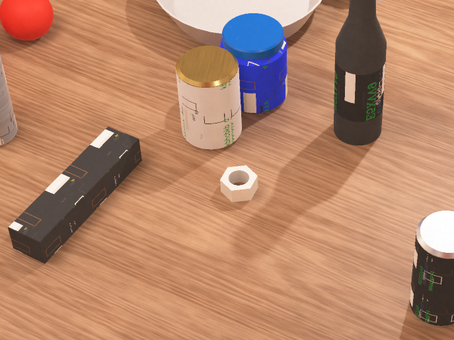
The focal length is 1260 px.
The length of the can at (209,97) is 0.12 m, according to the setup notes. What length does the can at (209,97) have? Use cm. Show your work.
True span ≈ 12.0 cm (your figure)
So the length is 12.0 cm.
